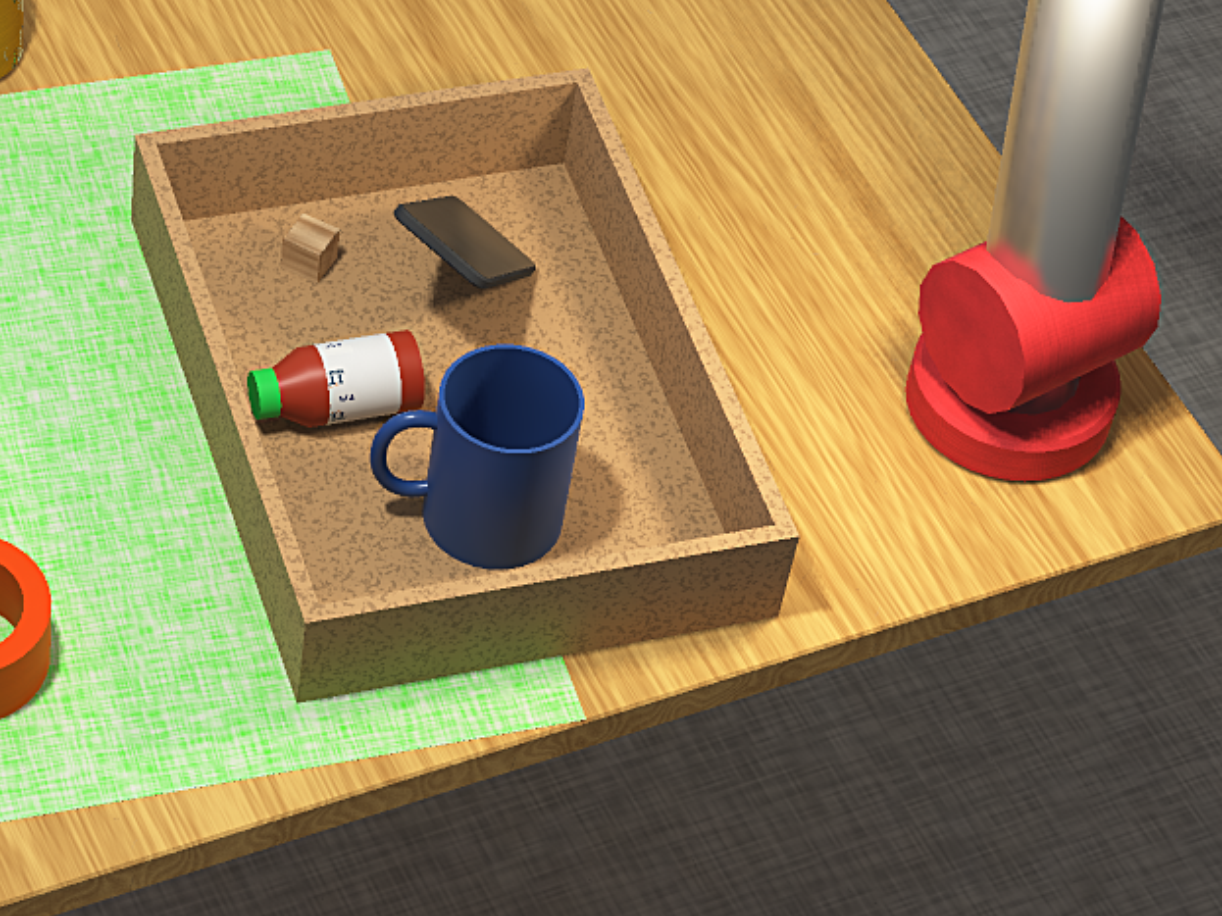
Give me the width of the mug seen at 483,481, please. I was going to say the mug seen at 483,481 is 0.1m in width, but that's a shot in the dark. 0.12m.
